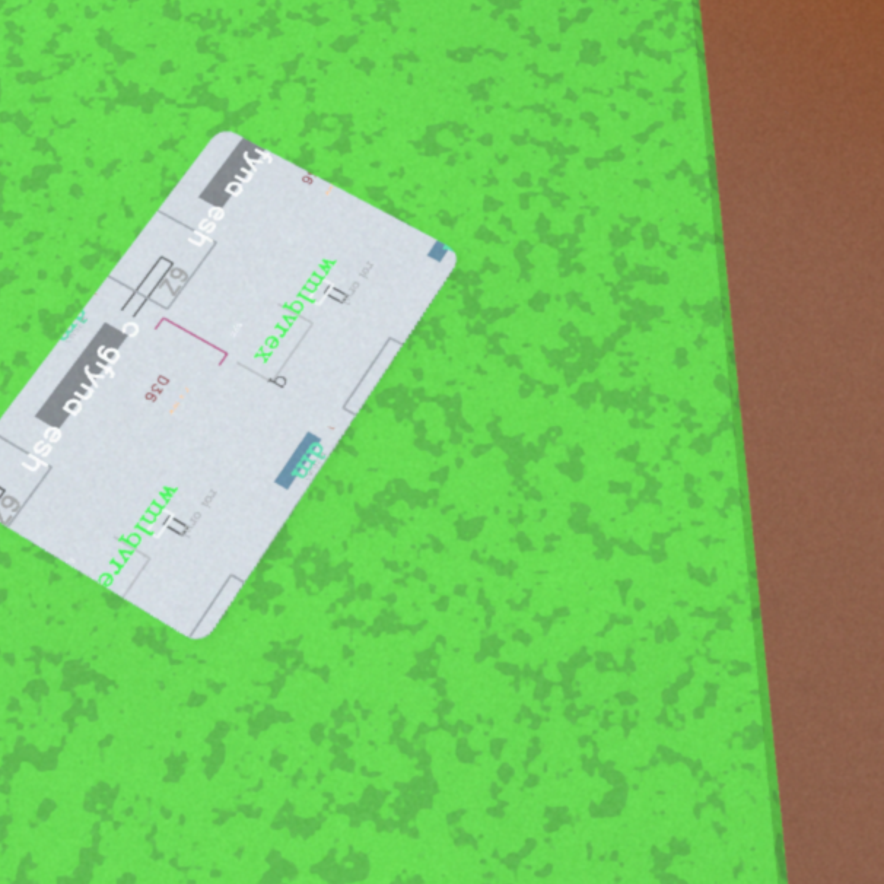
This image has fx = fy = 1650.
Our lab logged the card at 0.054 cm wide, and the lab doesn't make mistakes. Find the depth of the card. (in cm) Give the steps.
0.054 cm can't be right, so I'll go by the picture.
Actual span ≈ 5.4 cm
Edge pixels: (91, 297), (328, 455)
Span in the image = √((328 - 91)² + (455 - 297)²) = 285 px
Distance = focal length × actual span / span in the image = 1650 × 5.4 / 285 = 31.3 cm
